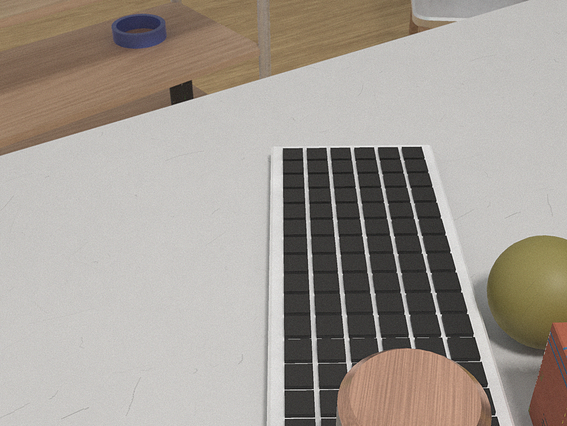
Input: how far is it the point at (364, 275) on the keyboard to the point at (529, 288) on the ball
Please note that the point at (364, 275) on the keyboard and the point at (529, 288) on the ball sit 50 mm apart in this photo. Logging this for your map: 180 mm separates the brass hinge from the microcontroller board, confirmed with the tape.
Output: That's given as 50 mm.
